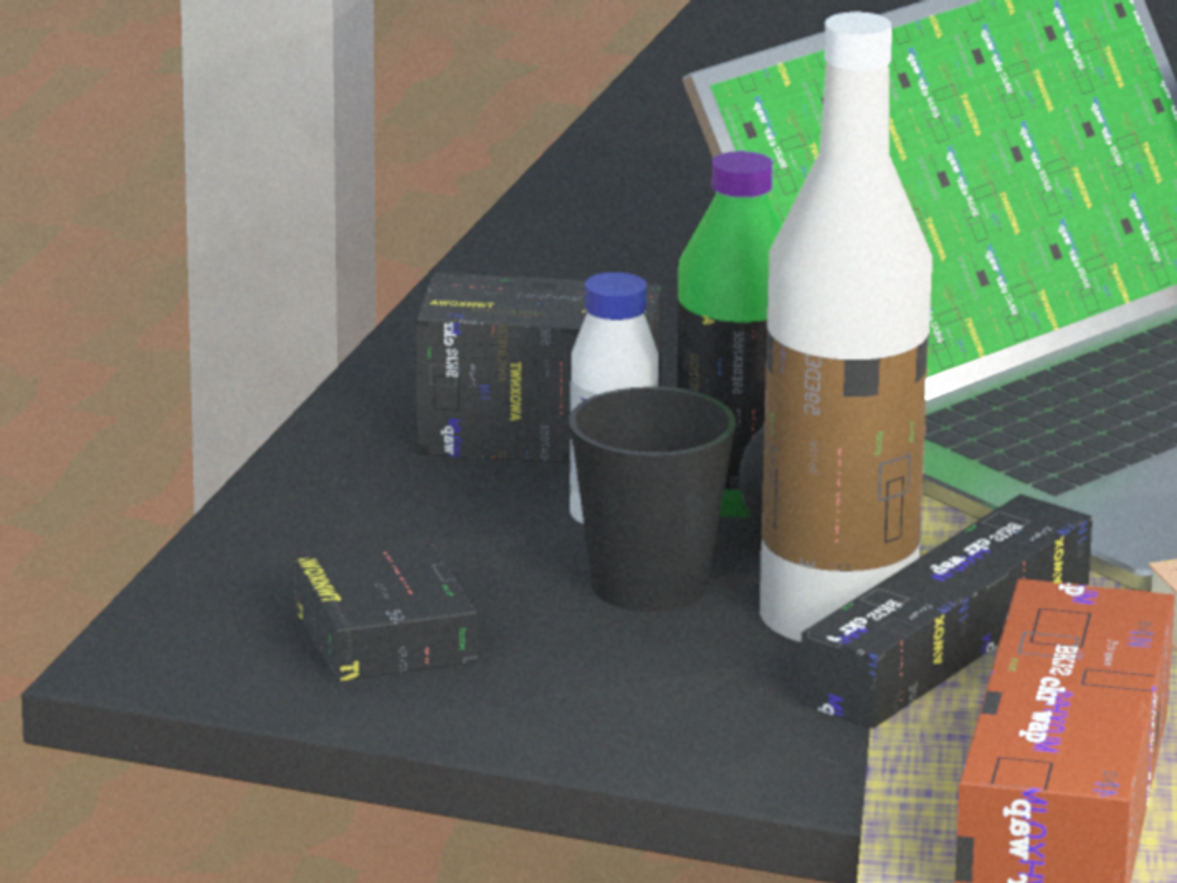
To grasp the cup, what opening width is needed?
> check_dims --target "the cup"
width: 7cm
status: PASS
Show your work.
Actual size ≈ 7.0 cm (as stated)
There's nothing to calculate: the width is 7.0 cm.
